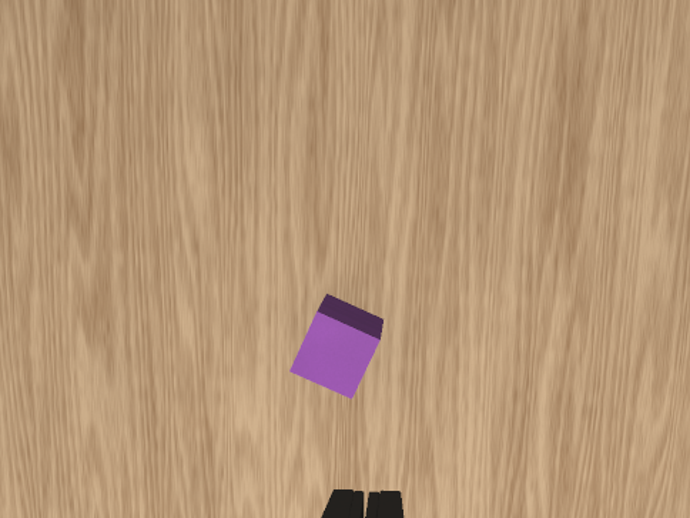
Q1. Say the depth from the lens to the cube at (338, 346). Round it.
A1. 9 inches

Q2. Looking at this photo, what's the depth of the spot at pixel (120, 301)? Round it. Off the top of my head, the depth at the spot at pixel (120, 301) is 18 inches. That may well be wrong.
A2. 11 inches

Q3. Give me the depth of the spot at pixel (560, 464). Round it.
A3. 10 inches

